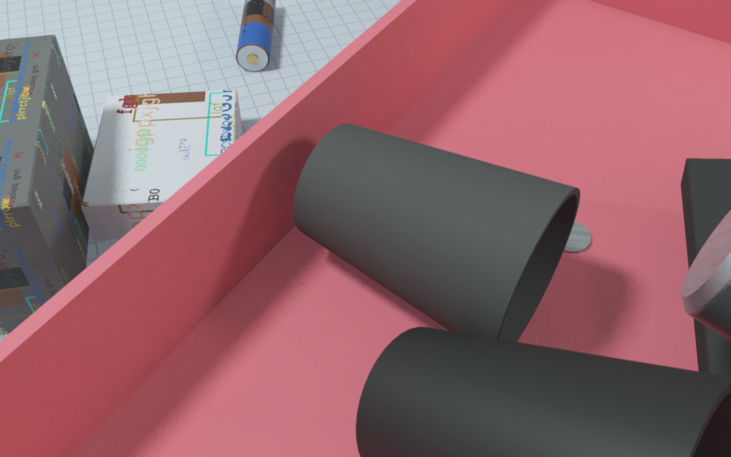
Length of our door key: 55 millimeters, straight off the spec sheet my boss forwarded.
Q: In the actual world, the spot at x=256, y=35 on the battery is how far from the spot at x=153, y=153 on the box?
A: about 124 millimeters
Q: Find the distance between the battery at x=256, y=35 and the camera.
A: about 475 millimeters
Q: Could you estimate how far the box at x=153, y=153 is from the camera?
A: about 393 millimeters
